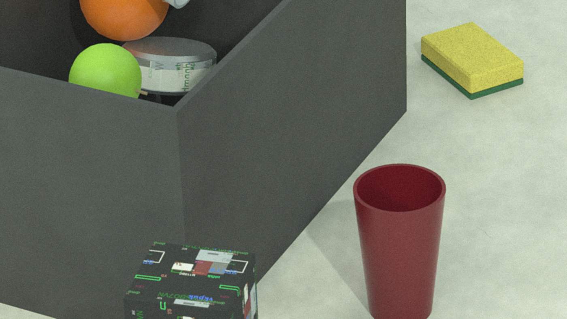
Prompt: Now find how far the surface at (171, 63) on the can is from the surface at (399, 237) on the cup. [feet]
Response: about 1.1 feet

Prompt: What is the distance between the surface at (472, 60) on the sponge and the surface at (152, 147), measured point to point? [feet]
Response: about 1.6 feet

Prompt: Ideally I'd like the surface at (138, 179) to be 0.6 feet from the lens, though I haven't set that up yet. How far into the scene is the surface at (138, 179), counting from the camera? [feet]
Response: about 5.6 feet

